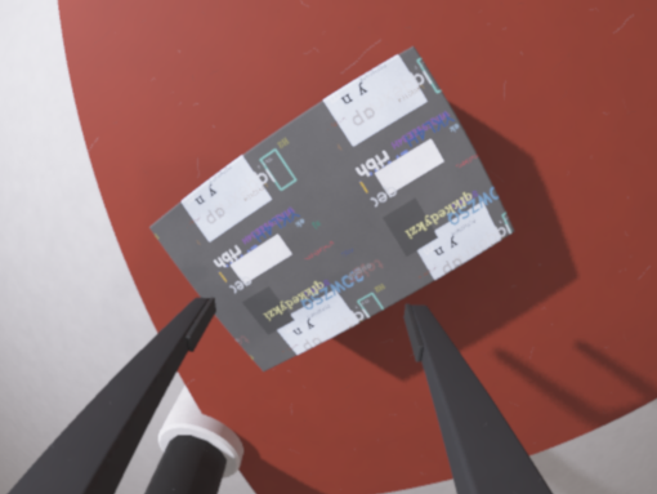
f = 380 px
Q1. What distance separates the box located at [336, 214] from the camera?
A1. 179 millimetres

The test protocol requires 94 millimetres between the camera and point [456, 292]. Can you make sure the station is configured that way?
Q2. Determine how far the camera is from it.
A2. 280 millimetres

